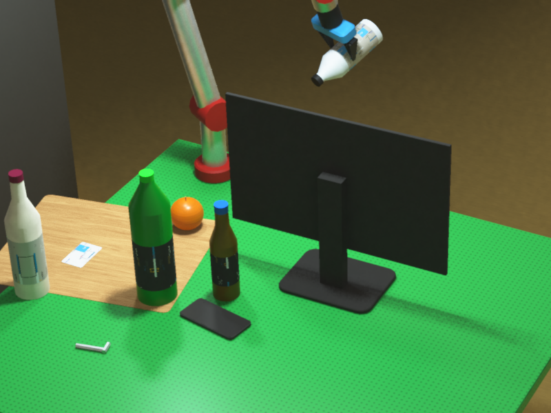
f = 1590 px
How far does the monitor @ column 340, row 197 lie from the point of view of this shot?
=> 330 cm
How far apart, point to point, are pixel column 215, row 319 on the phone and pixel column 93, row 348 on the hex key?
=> 26 cm
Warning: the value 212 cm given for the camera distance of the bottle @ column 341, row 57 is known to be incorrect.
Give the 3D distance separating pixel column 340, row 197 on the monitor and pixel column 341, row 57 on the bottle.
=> 65 cm
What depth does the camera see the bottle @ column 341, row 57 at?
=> 385 cm
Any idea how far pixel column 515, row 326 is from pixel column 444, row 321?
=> 15 cm
